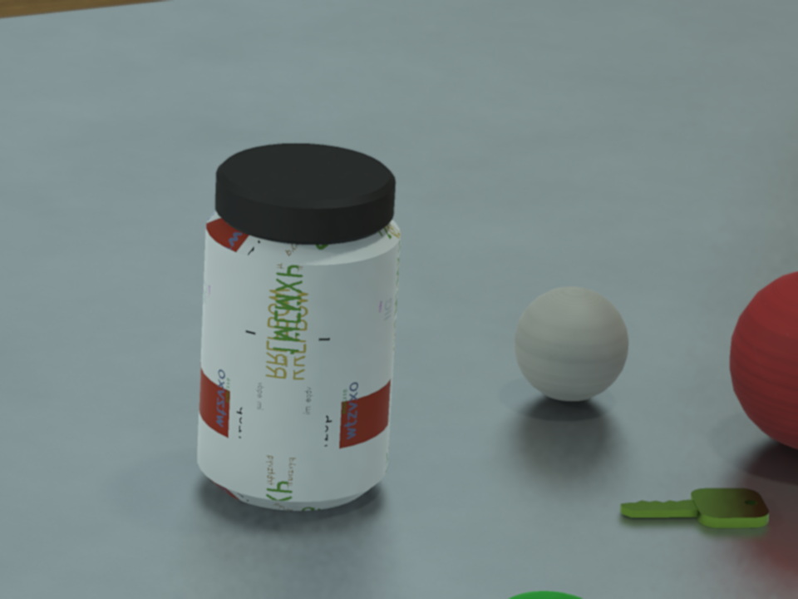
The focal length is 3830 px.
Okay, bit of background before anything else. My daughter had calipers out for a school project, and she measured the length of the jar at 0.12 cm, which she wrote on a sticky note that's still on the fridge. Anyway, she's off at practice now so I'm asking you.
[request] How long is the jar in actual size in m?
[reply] 0.12 cm can't be right. It looks like about 0.12 m.
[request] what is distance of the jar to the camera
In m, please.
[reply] 1.21 m
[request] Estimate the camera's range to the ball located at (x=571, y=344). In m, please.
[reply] 1.31 m
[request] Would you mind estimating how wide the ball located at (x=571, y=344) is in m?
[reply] 0.04 m
